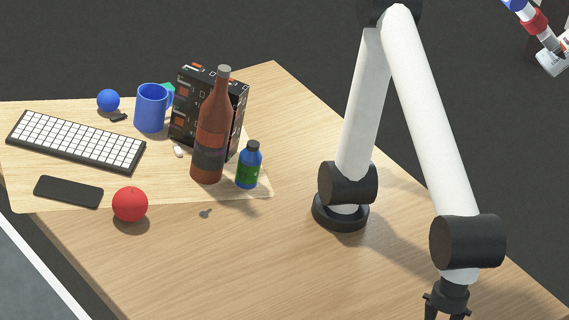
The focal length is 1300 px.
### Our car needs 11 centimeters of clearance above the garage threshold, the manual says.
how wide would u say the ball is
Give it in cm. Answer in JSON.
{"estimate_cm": 6}

